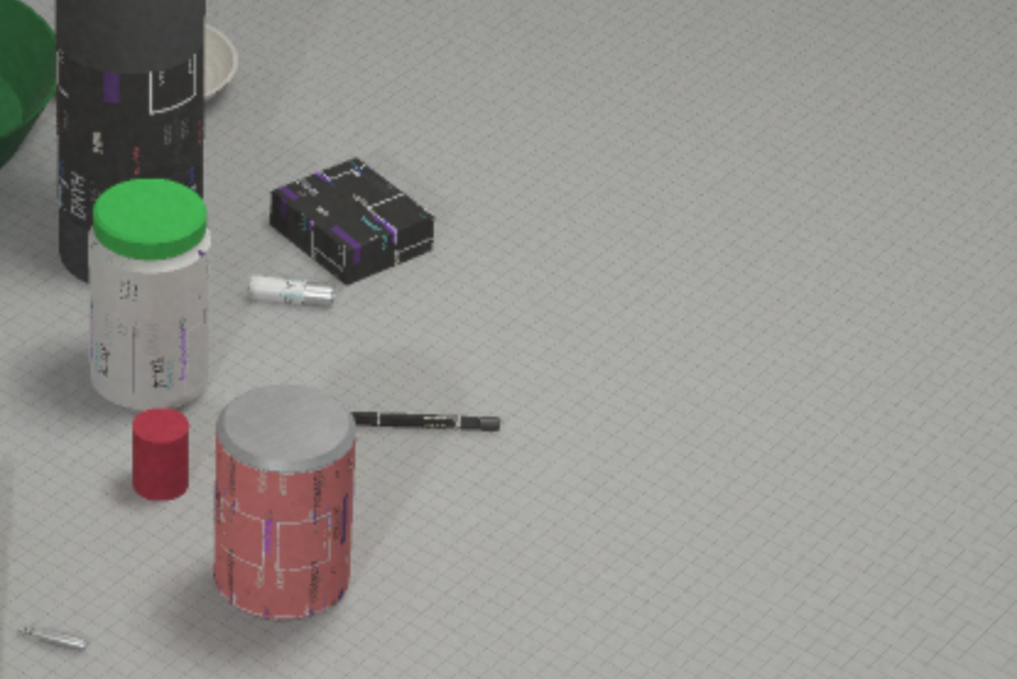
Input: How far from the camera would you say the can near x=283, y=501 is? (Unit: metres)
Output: It's about 1.86 m away.
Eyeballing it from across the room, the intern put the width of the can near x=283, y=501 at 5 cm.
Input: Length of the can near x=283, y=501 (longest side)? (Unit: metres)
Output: 0.12 m or so.
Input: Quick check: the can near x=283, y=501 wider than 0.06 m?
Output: Yep.
